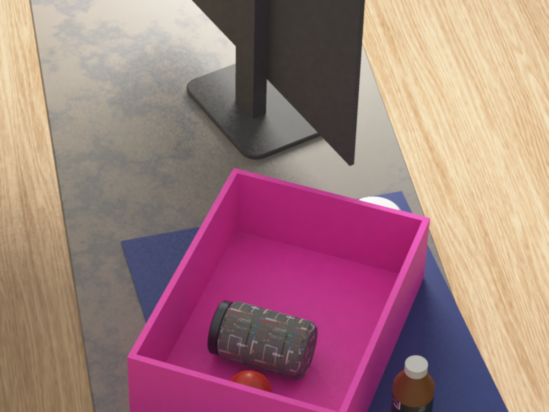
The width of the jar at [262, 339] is 0.3ft.
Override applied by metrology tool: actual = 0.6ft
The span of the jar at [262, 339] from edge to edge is 0.6ft.
